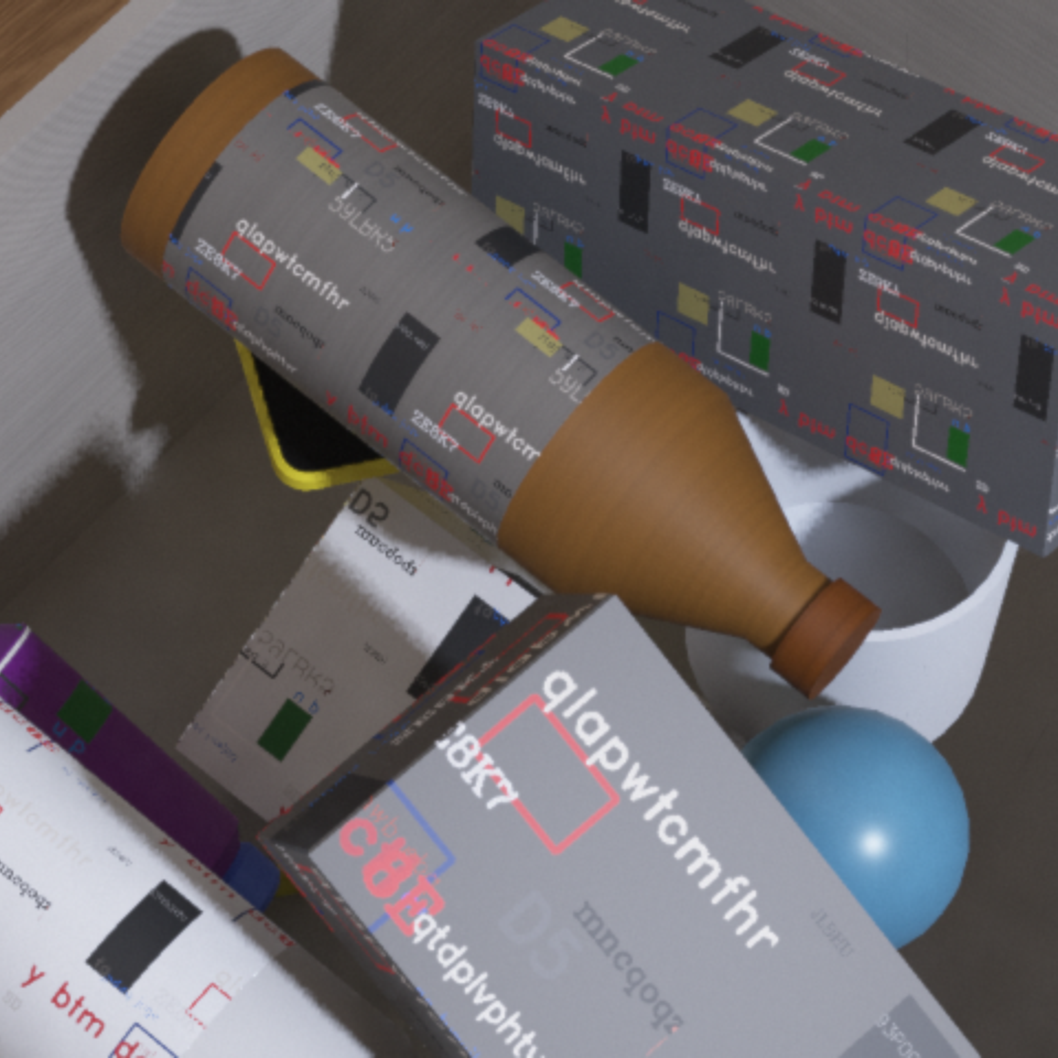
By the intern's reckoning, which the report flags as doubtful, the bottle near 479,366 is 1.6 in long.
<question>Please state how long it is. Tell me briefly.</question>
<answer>Along its longest axis, the bottle near 479,366 measures 8.8 in.</answer>
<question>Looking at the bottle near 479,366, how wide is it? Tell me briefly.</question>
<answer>The span of the bottle near 479,366 from edge to edge is 2.7 in.</answer>
